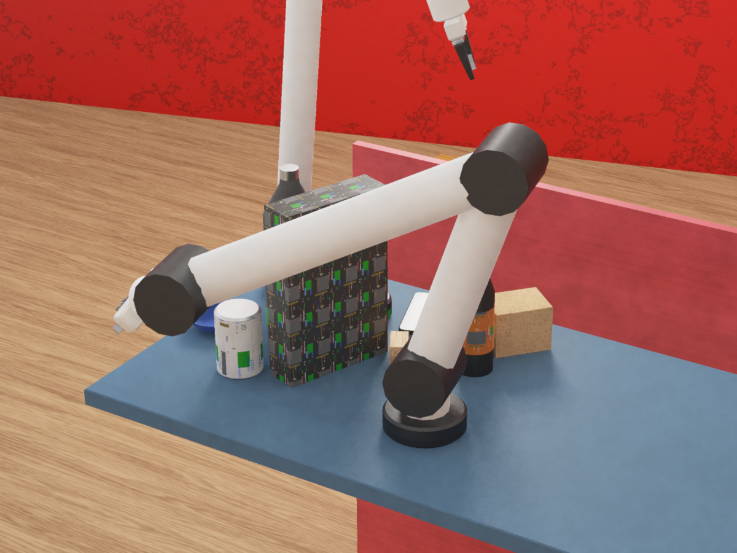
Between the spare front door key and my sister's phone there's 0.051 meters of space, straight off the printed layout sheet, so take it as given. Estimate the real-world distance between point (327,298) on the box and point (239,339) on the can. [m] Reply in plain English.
In the real scene, point (327,298) on the box and point (239,339) on the can are separated by 0.15 meters, point to point.
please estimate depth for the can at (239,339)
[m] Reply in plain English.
The scene depth at the can at (239,339) is 2.78 meters.
